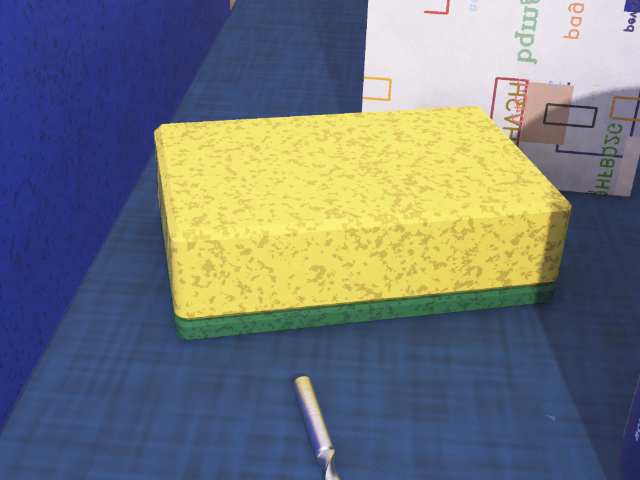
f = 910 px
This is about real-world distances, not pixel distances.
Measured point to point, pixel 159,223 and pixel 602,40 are 154 millimeters apart.
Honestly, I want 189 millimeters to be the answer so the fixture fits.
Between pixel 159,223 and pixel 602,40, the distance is 154 millimeters.
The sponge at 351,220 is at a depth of 234 millimeters.
